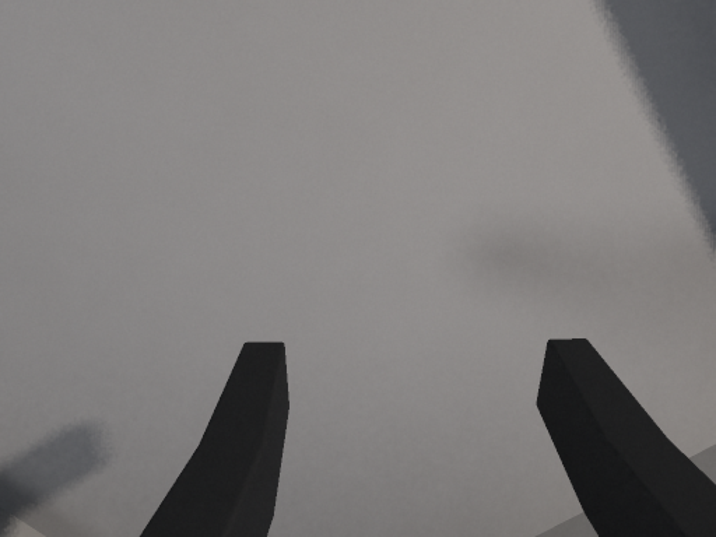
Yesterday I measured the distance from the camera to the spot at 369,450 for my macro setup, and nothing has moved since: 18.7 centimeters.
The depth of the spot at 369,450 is 18.7 centimeters.
